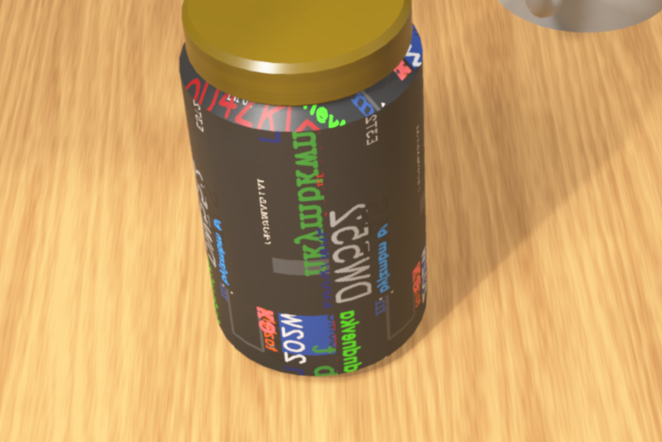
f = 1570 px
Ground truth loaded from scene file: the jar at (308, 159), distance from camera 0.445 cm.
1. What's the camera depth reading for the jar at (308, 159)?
About 0.445 m, going by the photo. Is 0.445 cm a typo?
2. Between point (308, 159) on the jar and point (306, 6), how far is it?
0.044 m
